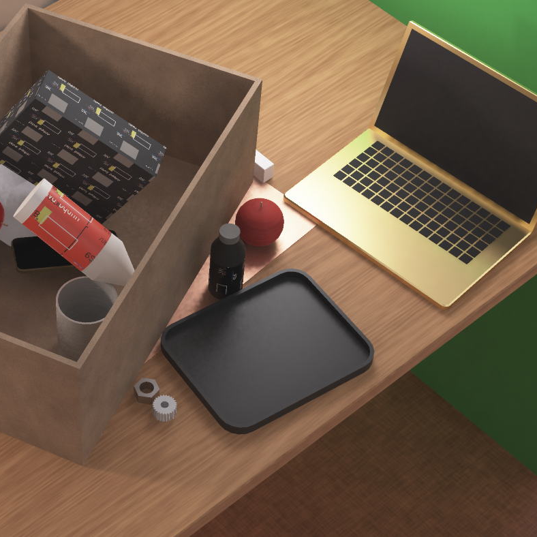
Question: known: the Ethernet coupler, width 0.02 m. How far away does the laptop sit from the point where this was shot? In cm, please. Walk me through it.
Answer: Actual size ≈ 32.2 cm
Endpoints: (372, 118), (534, 230)
Apparent size = √((534 - 372)² + (230 - 118)²) = 197 px
Focal length ≈ 1570 px
Distance = focal length × actual size / apparent size = 1570 × 32.2 / 197 = 256.6 cm
